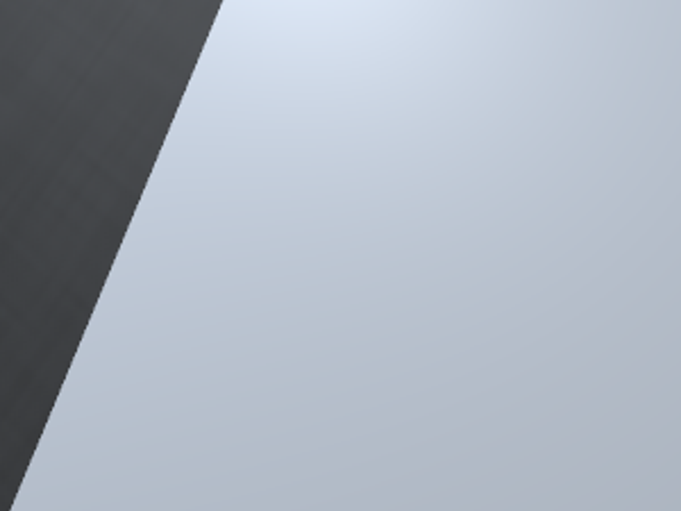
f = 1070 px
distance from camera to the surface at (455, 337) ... 26 centimetres
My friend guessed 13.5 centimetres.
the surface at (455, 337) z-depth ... 26 centimetres
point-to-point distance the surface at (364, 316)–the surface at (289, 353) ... 2.2 centimetres
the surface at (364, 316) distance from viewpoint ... 27.4 centimetres
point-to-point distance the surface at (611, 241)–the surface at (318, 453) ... 8.8 centimetres
